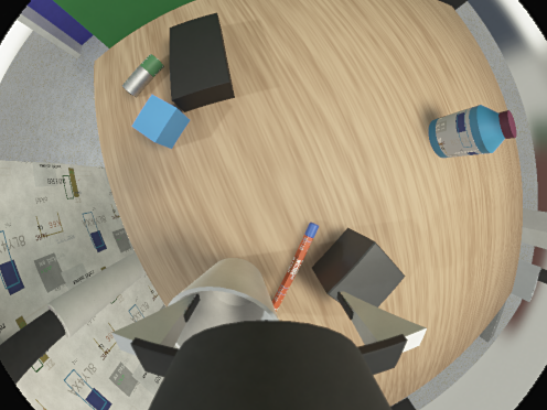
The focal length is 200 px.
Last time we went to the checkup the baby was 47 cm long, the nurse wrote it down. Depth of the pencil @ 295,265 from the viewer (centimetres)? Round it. 19 cm
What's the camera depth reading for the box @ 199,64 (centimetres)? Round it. 14 cm
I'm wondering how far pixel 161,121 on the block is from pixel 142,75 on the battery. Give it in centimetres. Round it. 8 cm
